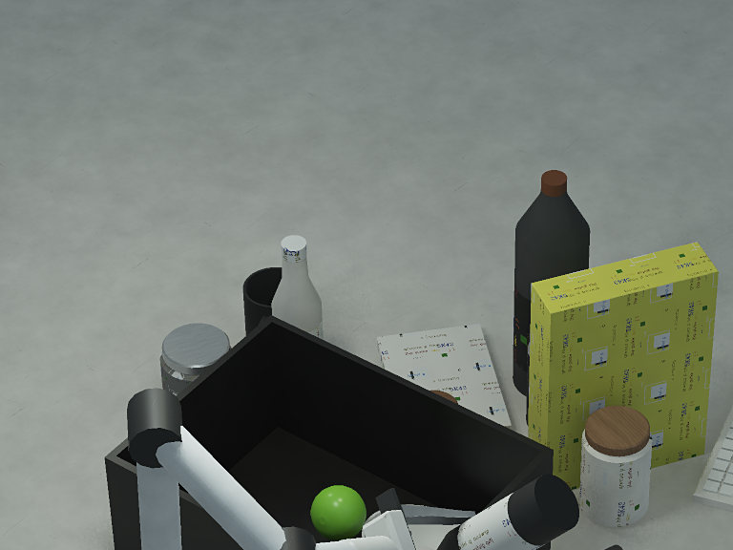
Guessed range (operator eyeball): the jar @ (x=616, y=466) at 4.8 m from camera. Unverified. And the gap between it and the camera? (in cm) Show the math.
True size ≈ 7.8 cm
Endpoints: (581, 465), (650, 467)
Apparent size = sqrt((650 - 581)^2 + (467 - 465)^2) = 69 px
Focal length ≈ 2900 px
Distance from the camera = focal length * true size / apparent size = 2900 * 7.8 / 69 = 327.8 cm
